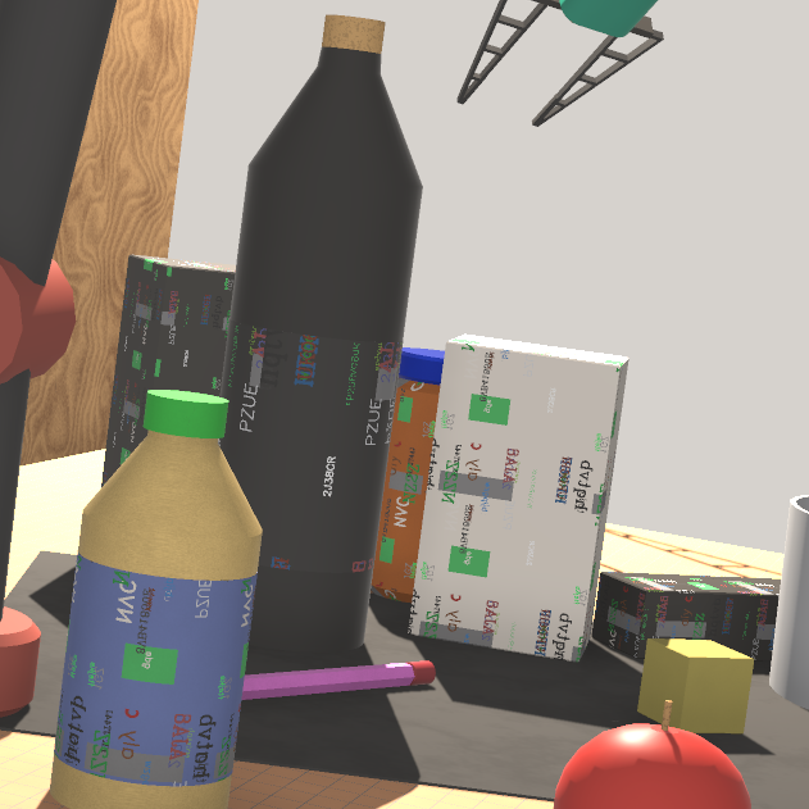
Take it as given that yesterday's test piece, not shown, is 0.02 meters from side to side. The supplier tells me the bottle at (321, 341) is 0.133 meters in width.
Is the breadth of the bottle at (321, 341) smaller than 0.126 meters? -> No
